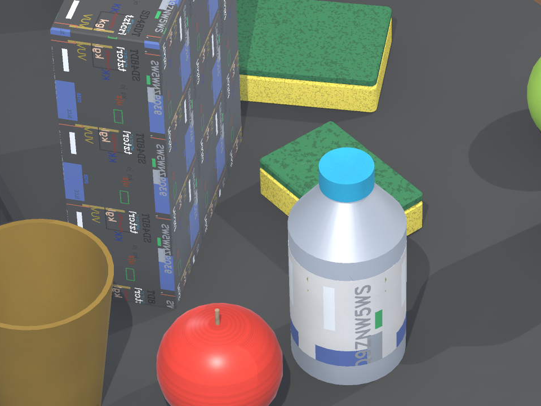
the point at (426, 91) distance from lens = 1.92 meters
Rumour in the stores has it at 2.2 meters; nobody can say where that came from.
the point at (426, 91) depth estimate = 1.92 meters
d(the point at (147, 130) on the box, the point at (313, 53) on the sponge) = 0.24 meters
